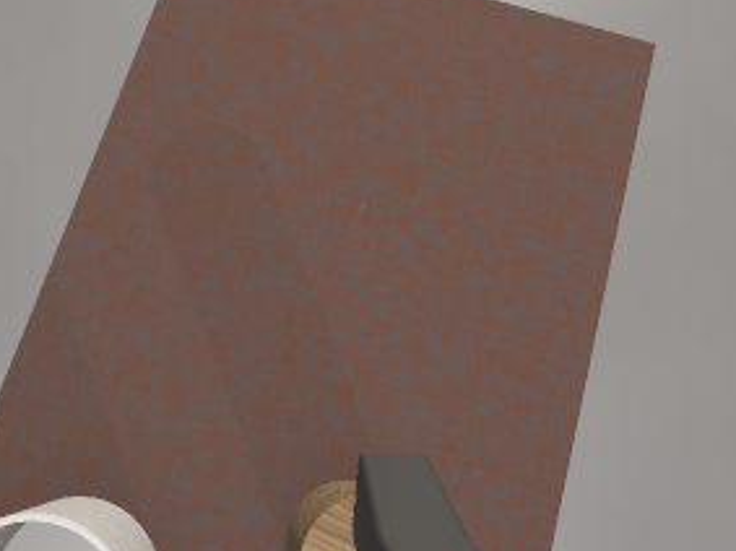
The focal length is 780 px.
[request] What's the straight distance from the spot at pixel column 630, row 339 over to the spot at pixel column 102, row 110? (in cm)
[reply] They're about 31.1 centimeters apart.
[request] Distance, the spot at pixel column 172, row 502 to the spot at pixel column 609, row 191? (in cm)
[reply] 28.7 centimeters
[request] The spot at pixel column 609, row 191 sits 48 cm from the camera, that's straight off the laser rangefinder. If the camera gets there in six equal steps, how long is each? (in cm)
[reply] That would be 8 centimeters.
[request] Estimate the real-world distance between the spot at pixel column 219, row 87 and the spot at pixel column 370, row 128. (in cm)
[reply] 9.5 centimeters
